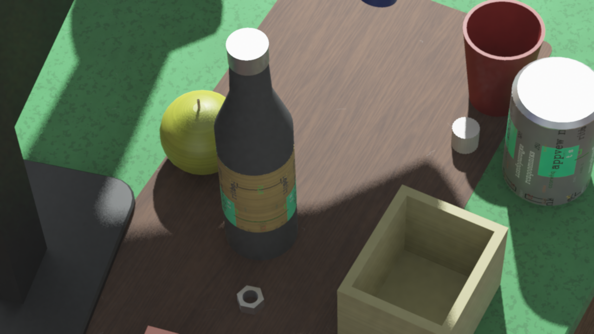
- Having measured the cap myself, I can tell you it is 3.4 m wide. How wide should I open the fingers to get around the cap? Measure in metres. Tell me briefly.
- It looks closer to 0.022 m, so I'd double-check that 3.4 m.
